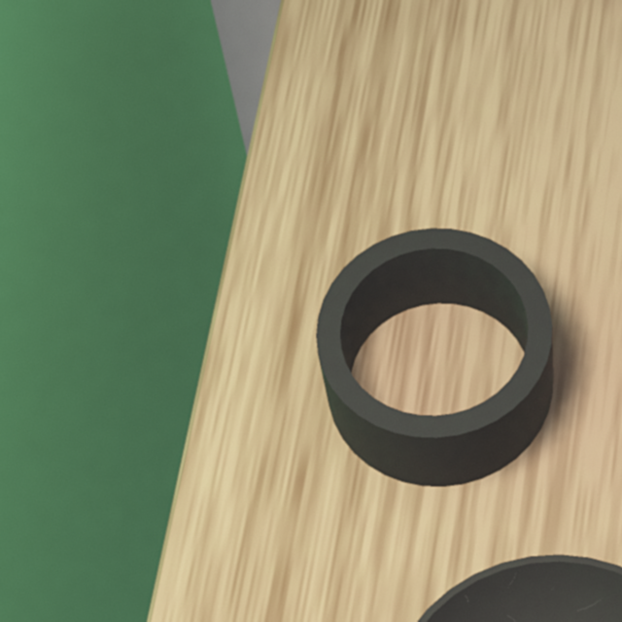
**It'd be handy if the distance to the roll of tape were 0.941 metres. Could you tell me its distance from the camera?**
It's roughly 0.992 metres from the lens.

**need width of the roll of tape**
Close to 0.094 metres.

